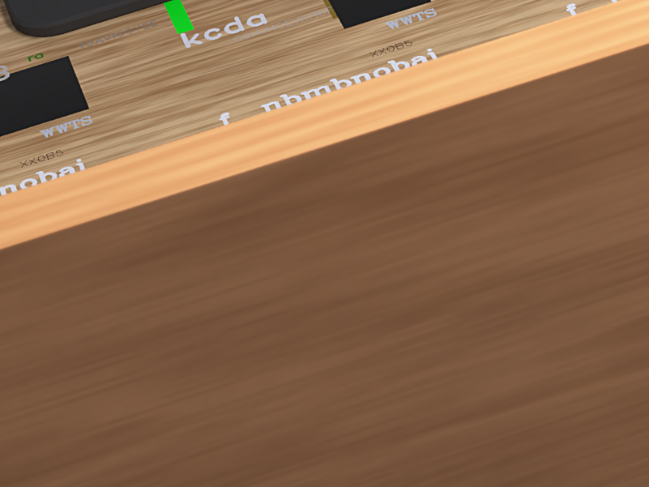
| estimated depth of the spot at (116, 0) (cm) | 163.4 |
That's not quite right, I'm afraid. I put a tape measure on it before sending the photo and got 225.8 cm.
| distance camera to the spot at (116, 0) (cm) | 225.8 |
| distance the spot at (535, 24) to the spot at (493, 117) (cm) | 126.2 |
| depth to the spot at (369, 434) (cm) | 96.1 |
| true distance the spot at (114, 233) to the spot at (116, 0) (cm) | 139.1 |
